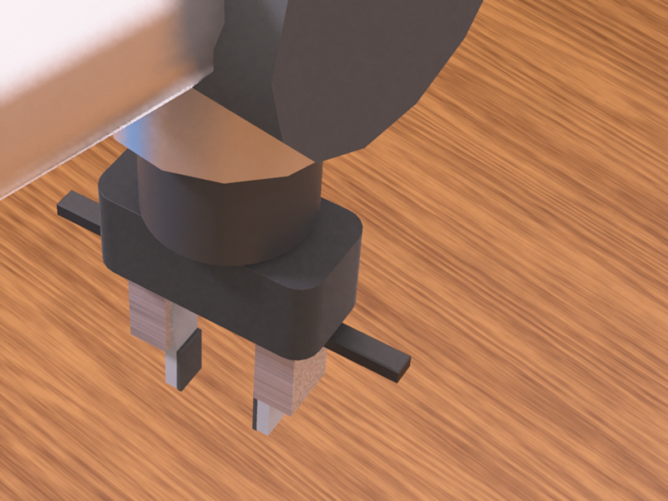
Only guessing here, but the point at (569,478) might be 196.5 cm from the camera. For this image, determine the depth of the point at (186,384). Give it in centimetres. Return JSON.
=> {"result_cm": 63.5}
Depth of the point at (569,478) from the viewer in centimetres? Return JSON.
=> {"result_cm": 177.9}
